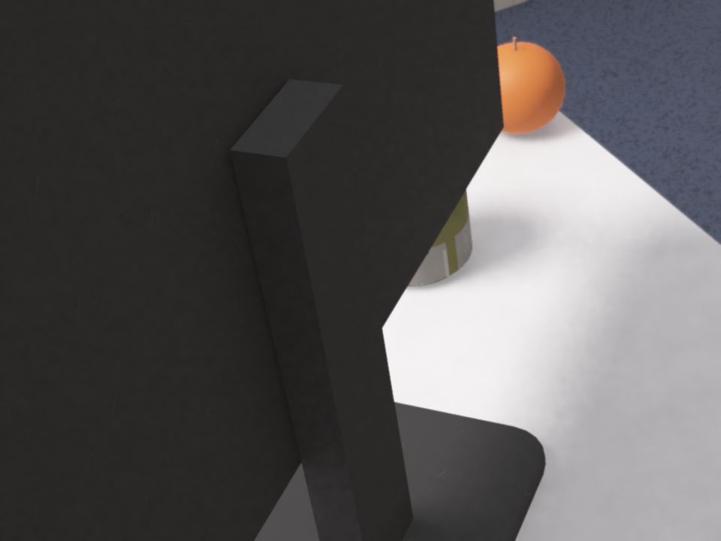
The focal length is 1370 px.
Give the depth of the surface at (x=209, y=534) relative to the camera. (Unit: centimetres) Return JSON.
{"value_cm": 58.1}

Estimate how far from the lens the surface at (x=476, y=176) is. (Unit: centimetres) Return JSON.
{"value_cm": 99.8}

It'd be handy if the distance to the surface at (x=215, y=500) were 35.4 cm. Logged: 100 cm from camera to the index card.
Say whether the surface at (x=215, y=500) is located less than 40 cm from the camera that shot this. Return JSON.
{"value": false}

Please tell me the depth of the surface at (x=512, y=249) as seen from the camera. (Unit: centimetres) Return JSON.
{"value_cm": 92.5}

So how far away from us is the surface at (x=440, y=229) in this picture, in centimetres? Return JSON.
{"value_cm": 78.5}

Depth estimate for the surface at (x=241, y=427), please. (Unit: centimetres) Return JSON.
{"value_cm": 59.3}

